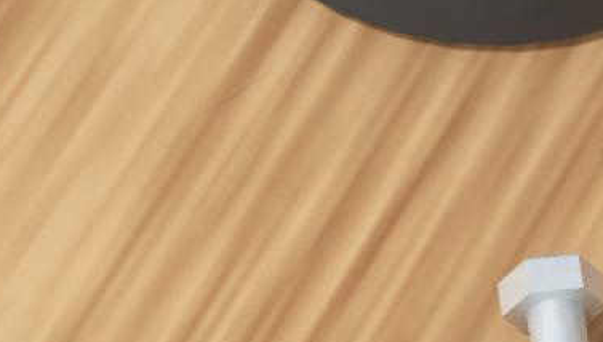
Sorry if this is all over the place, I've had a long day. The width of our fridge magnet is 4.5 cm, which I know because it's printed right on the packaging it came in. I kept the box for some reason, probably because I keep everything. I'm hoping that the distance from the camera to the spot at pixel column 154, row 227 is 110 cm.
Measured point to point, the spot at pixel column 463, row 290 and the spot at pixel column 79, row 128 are 8.9 cm apart.
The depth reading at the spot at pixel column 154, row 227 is 85.8 cm.
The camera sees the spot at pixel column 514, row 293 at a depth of 83.3 cm.
